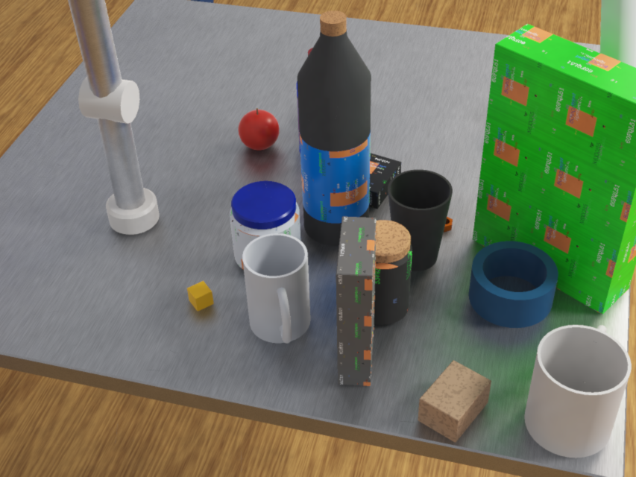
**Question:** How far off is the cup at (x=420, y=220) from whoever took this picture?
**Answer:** 111.5 cm, roughly.

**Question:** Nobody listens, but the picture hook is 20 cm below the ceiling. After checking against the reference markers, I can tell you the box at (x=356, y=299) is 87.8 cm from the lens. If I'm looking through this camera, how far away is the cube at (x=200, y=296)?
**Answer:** The camera is 103.7 cm from the cube at (x=200, y=296).

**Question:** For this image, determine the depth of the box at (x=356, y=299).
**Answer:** You said it's 87.8 cm.

